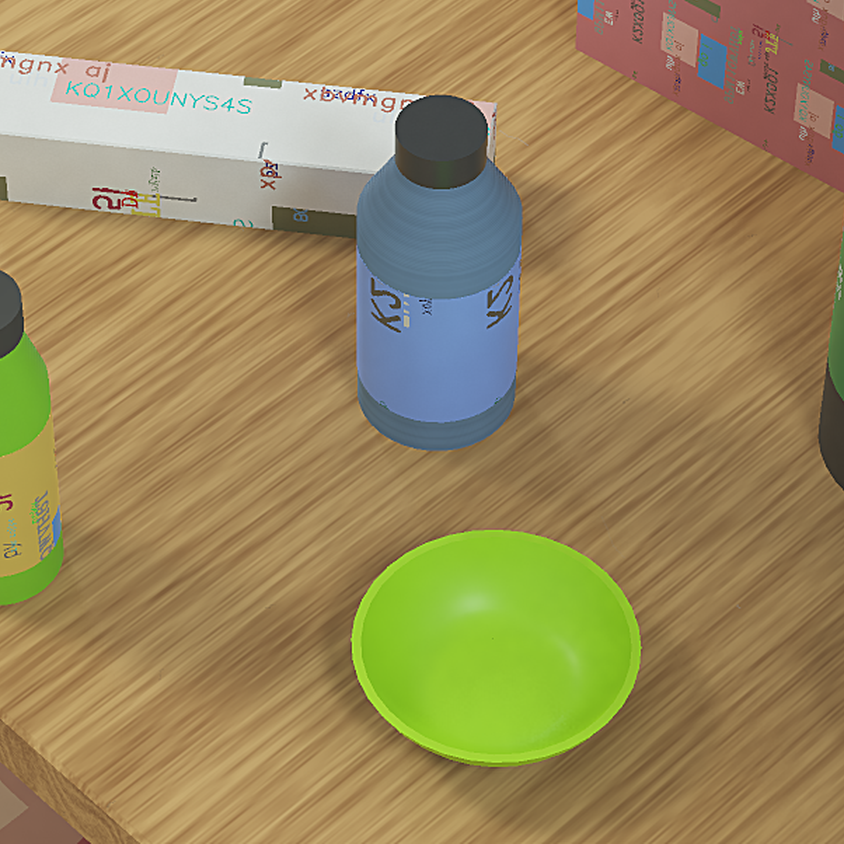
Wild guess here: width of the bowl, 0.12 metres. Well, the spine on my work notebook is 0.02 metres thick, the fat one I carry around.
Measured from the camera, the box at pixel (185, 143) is 1.38 metres away.
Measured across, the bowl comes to 0.09 metres.
